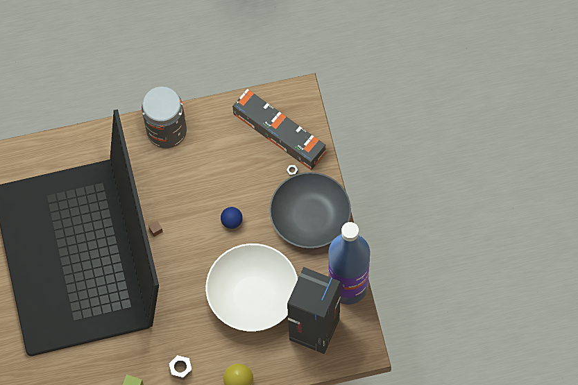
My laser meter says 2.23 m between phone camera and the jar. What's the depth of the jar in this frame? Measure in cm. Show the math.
Distance from the camera = 223.0 cm, as given
There's nothing to calculate: the depth is 223.0 cm.
